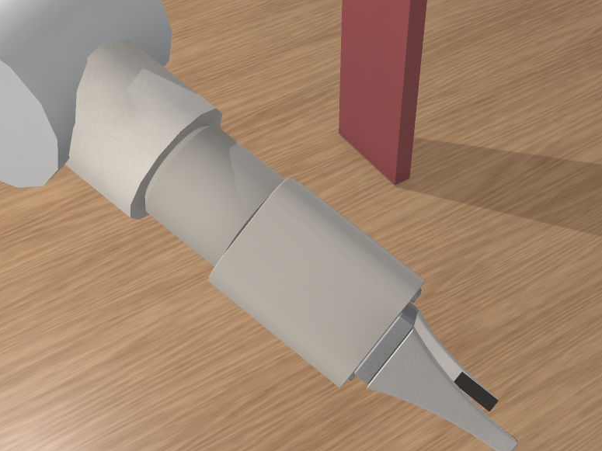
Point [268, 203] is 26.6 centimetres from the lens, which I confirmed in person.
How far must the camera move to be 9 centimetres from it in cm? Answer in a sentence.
Going by the figure you gave, it's 17.6 centimetres.
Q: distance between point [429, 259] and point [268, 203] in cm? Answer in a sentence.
It comes to 109.9 centimetres.
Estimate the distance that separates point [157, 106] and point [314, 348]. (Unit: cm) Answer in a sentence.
I get 8.3 centimetres.
